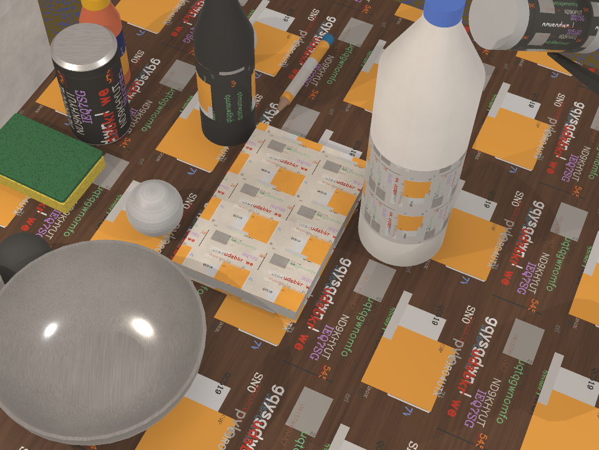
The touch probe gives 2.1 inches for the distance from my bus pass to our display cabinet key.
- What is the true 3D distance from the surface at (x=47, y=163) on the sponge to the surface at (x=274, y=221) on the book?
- About 9.6 inches.
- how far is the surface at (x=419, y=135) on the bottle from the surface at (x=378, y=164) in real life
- I get 2.8 inches.
